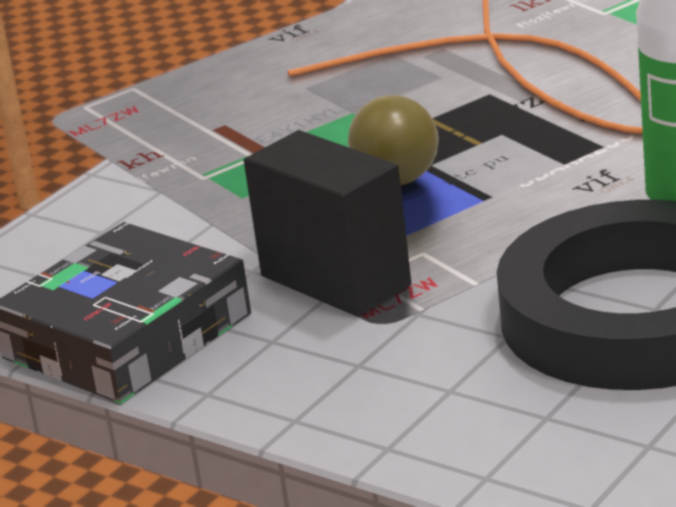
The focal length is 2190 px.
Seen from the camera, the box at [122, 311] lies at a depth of 0.911 metres.
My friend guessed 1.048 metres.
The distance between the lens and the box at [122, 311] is 0.911 metres.
